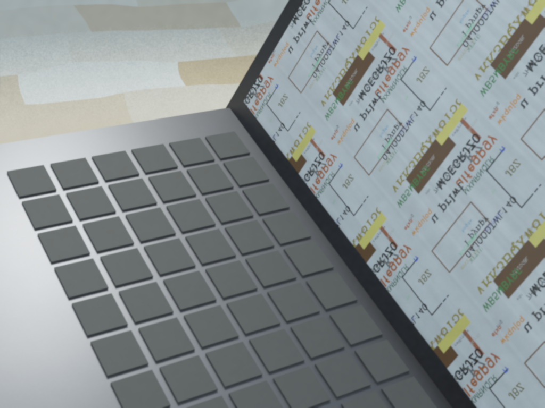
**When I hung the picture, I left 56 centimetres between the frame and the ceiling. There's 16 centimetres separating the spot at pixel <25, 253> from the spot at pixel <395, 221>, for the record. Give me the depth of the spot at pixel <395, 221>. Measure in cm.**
40.5 centimetres.

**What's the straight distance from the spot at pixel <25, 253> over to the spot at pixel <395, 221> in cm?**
16 centimetres.

